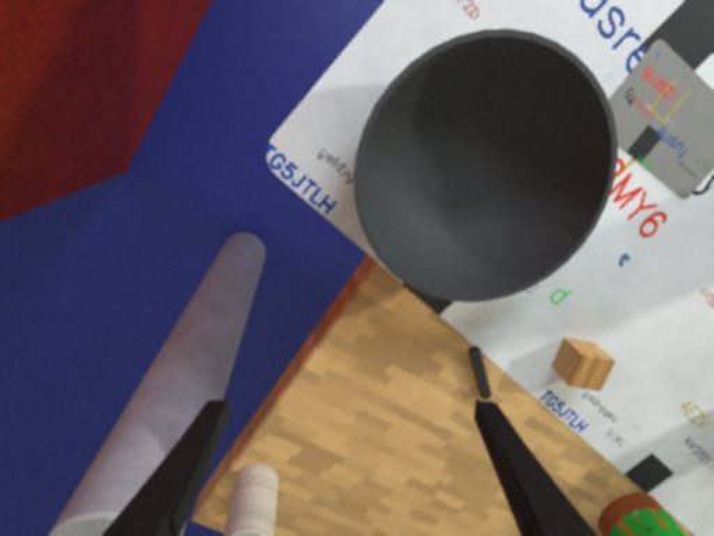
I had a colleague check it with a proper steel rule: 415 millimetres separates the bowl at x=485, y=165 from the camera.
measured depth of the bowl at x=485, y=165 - 415 millimetres
